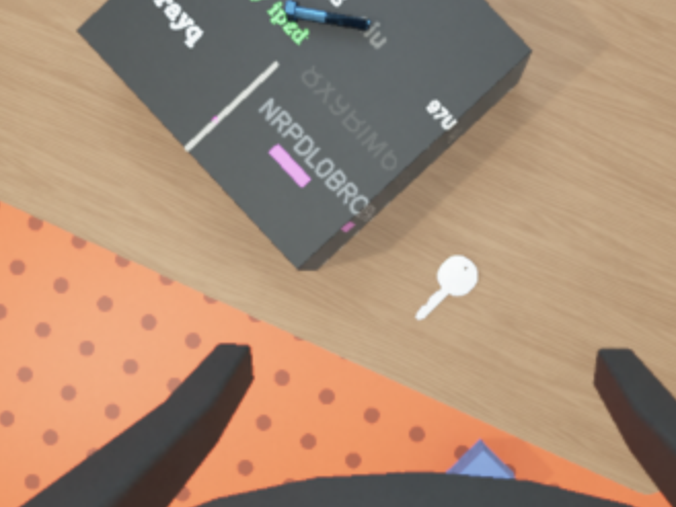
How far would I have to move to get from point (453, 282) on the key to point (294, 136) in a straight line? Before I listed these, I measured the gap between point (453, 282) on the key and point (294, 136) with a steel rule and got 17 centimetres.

Based on your figure, 17 centimetres.

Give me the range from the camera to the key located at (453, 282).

The depth is 46.3 centimetres.

